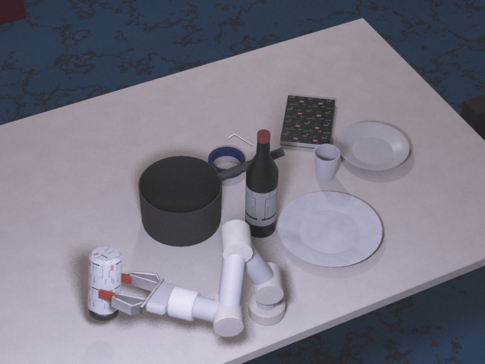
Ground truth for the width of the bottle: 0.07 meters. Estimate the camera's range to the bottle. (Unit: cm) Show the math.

Physical size ≈ 7.0 cm, as given
Opposite edges: (245, 182), (277, 184)
Size in the image = √((277 − 245)² + (184 − 182)²) = 32 px
Focal length ≈ 1090 px
Depth = focal length × physical size ÷ size in the image = 1090 × 7.0 ÷ 32 = 238.4 cm
